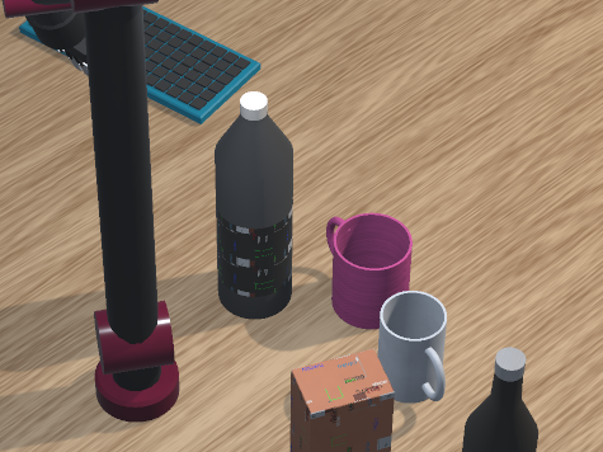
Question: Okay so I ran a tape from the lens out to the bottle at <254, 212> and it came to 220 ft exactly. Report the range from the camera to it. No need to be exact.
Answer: 220 ft can't be right. It looks like about 8 ft.

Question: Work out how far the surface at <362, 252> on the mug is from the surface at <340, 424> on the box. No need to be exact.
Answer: About 1 ft apart.

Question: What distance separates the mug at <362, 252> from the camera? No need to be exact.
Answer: The camera is 9 ft from the mug at <362, 252>.

